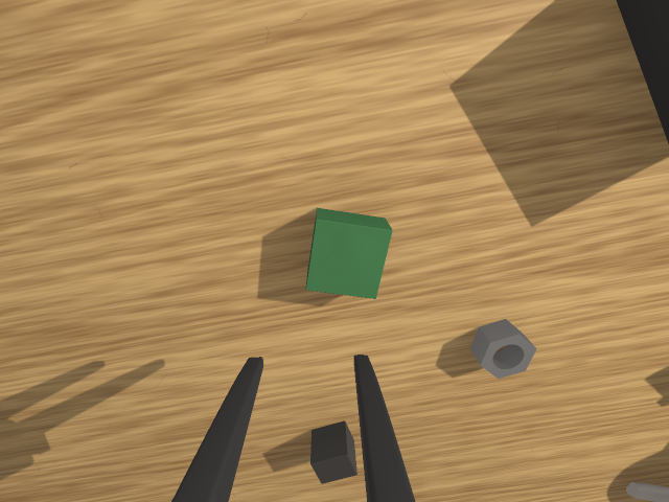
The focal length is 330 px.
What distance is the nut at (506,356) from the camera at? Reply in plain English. The nut at (506,356) sits about 8.9 in away.
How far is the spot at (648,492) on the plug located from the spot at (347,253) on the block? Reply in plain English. roughly 14.1 in
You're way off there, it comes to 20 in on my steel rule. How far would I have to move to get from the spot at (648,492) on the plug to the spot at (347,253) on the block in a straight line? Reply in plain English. I get 20 in.
